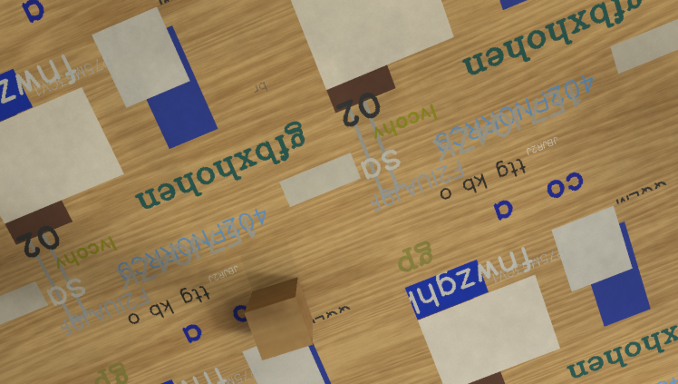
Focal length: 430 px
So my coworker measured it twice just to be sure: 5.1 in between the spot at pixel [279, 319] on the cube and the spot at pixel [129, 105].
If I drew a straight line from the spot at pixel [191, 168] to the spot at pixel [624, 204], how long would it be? 9 in.
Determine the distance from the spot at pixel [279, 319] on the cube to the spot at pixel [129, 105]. 5.1 in.
